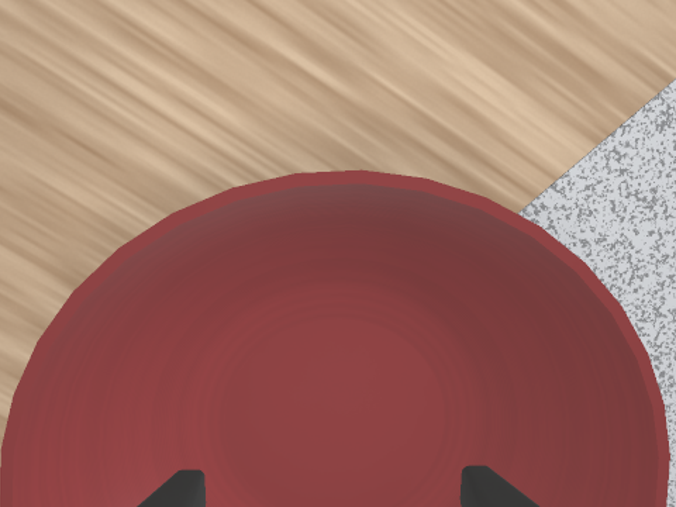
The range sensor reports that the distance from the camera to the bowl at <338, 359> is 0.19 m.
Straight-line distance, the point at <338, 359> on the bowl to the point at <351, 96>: 0.078 m.
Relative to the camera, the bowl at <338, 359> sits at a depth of 0.19 m.
